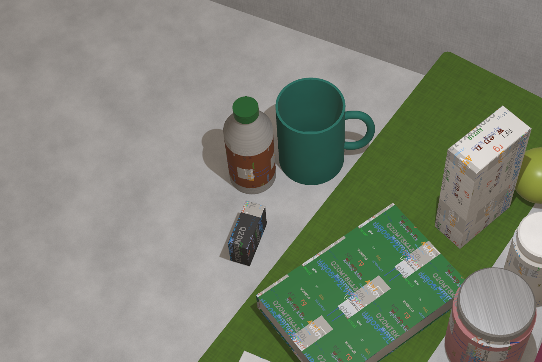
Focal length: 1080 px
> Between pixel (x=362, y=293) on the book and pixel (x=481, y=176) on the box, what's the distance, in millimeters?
Around 192 millimeters.
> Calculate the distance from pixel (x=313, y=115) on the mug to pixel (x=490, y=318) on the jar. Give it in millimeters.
Around 374 millimeters.
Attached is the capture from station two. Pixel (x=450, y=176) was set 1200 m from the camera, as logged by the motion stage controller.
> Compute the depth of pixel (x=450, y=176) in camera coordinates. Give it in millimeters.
About 1198 millimeters, going by the photo. Is 1200 m a typo?
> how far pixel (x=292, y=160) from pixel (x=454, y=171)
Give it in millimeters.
Around 220 millimeters.
